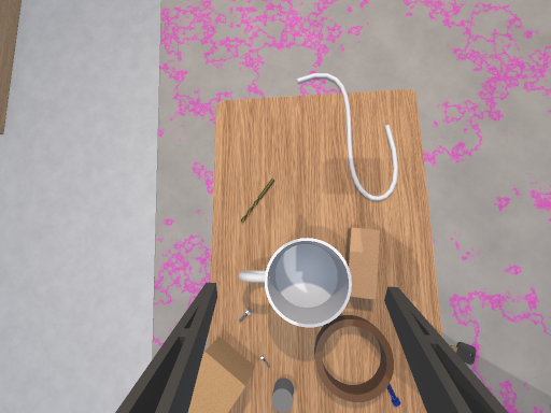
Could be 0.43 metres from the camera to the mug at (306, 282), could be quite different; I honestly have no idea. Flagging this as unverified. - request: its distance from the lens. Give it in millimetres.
367
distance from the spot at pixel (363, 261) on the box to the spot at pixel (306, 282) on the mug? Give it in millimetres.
81
